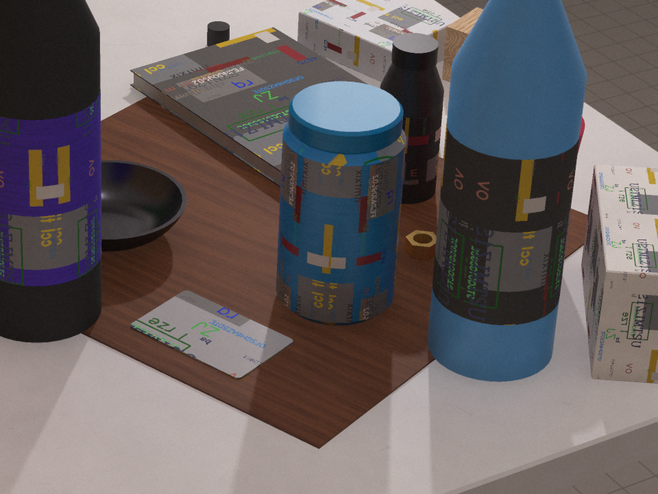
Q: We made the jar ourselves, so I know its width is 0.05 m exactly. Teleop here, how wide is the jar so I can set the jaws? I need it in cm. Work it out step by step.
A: Actual span = 5.0 cm, as given
There's nothing to calculate: the width is 5.0 cm.
